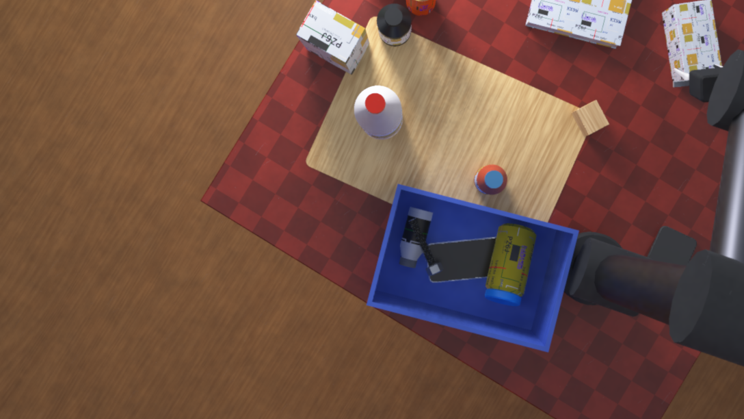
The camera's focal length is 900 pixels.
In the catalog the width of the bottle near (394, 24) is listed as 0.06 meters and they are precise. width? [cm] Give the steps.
Physical size ~ 6.0 cm (given)
There's nothing to calculate: the width is 6.0 cm.
